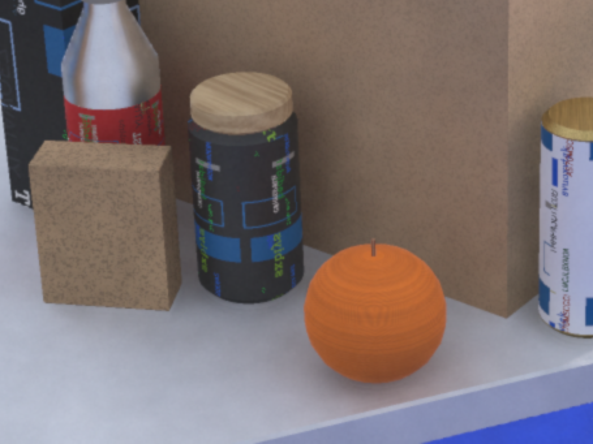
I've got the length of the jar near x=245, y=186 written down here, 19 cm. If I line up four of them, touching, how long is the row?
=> 76 cm
